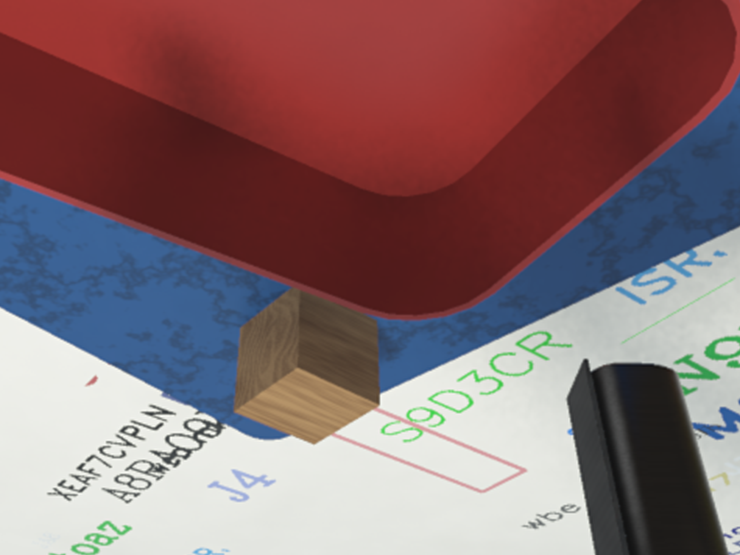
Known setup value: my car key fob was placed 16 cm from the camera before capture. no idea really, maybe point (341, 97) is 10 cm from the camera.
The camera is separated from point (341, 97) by 27 cm.
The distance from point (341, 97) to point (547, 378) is 18 cm.
